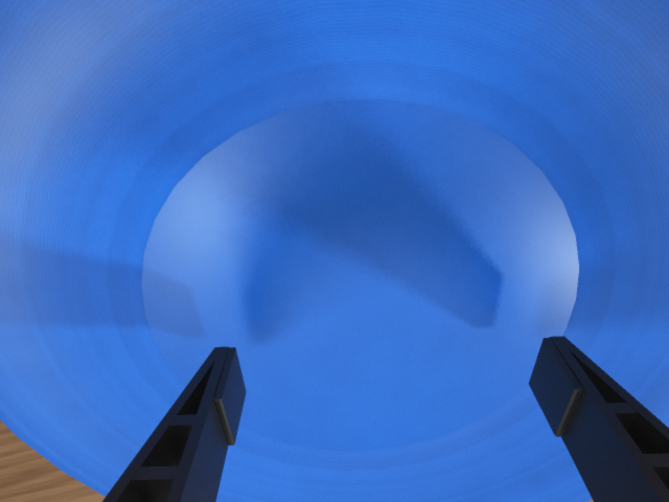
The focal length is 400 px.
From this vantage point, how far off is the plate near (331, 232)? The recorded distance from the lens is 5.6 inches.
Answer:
5.6 inches.
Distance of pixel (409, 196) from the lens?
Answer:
The depth is 5.3 inches.
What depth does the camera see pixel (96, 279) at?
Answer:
5.7 inches.
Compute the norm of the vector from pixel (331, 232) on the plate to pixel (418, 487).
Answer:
6.1 inches
